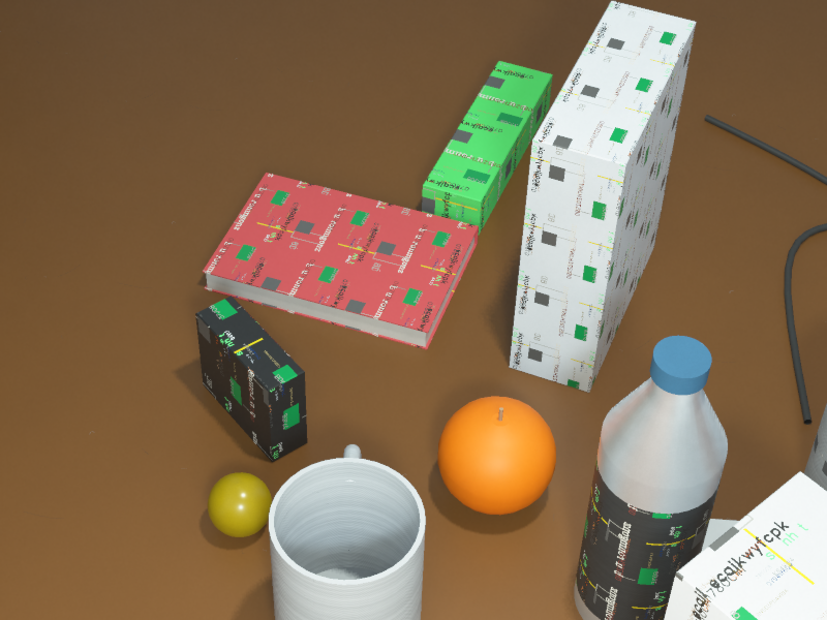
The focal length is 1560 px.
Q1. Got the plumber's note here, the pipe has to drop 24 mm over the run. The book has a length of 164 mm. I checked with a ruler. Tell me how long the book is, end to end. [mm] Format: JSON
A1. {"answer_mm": 164}

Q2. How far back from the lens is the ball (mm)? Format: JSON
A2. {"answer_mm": 904}

